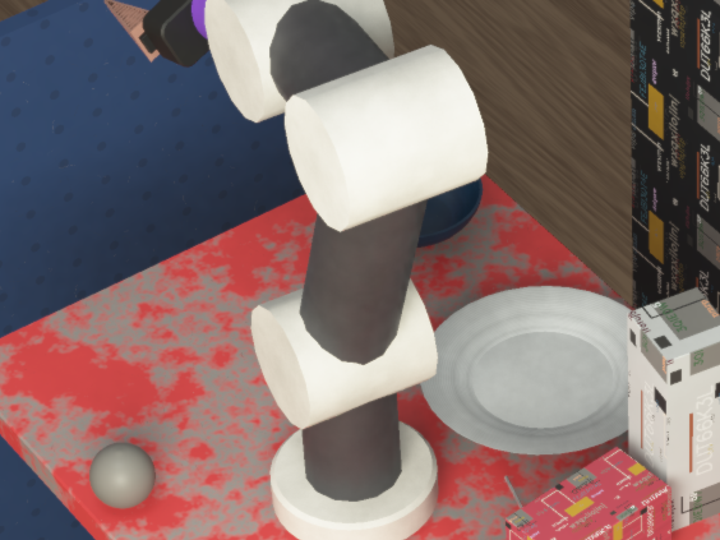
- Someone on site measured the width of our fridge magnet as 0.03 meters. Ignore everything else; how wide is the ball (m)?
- 0.06 meters
